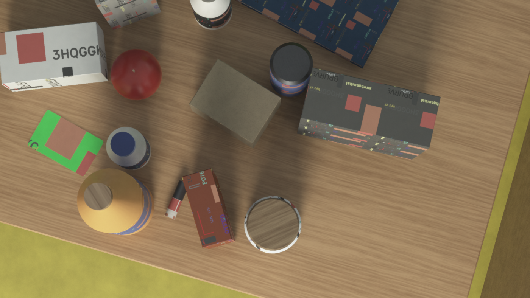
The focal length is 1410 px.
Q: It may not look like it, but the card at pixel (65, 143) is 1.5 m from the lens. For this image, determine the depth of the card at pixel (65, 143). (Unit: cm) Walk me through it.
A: Distance from the camera = 150.0 cm (your figure)
No estimate is needed, so the answer is 150.0 cm.
